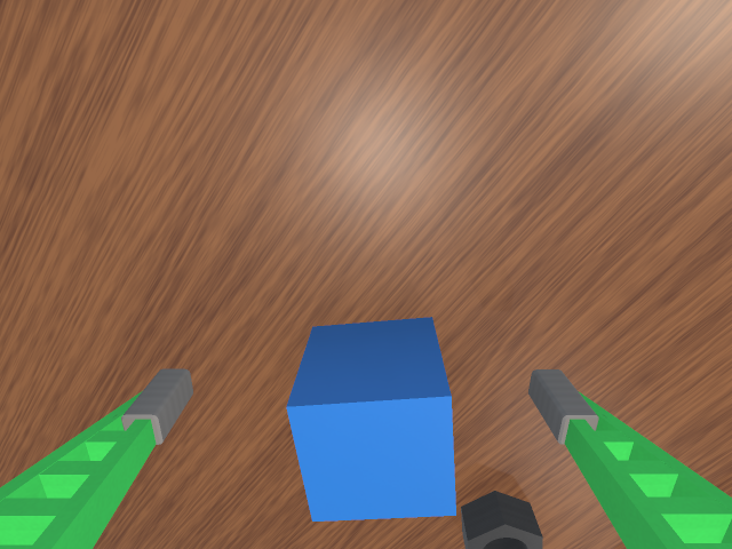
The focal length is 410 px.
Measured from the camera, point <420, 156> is 11 cm away.
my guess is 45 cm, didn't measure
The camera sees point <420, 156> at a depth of 11 cm.
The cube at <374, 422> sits 9 cm from the camera.
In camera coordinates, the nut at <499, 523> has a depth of 14 cm.
